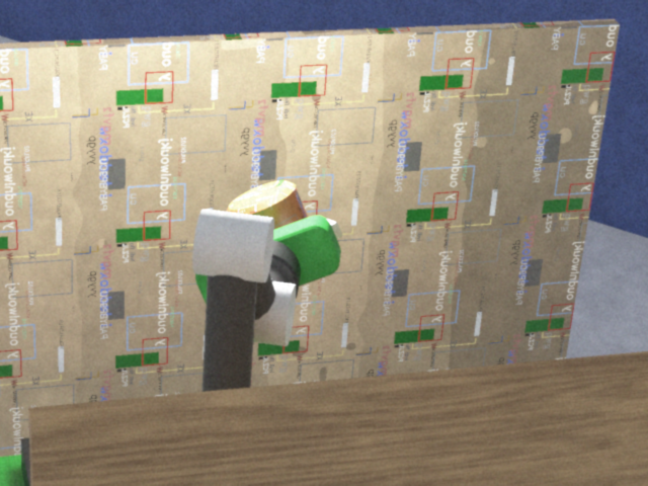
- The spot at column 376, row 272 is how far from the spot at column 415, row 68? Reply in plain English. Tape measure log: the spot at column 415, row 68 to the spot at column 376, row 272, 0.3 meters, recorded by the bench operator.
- 0.3 meters, as you mentioned.
